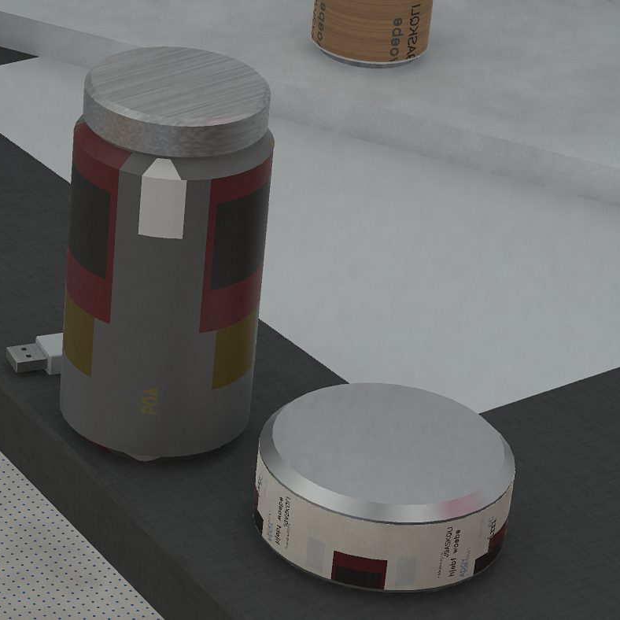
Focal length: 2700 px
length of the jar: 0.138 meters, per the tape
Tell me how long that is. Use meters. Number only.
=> 0.138
